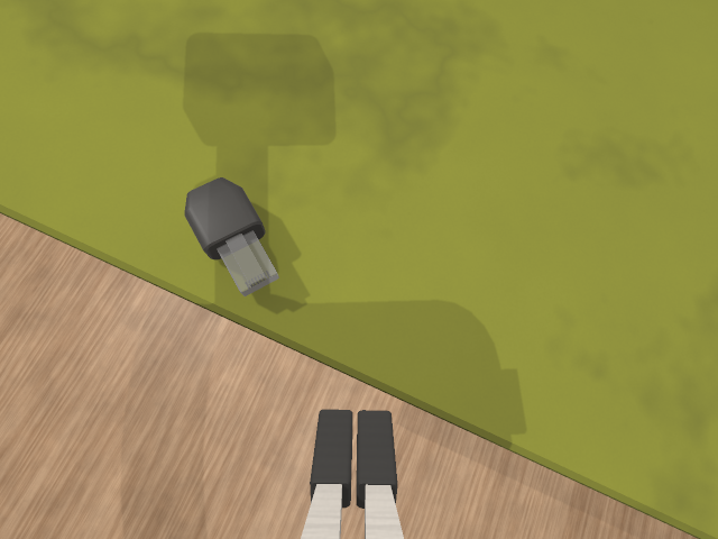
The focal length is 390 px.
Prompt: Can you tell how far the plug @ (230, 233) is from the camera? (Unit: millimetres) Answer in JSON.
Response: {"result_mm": 110}

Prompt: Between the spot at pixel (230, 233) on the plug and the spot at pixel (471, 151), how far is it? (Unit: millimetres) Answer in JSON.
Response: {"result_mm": 89}

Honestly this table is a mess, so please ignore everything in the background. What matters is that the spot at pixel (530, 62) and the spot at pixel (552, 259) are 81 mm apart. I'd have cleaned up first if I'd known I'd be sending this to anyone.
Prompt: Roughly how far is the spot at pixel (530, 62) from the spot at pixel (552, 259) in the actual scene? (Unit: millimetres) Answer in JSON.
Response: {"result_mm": 81}

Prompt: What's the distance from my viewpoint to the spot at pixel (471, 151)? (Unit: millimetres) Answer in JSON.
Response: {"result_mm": 141}

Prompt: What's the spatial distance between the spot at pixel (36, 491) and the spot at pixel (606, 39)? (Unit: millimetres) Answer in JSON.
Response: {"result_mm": 1091}

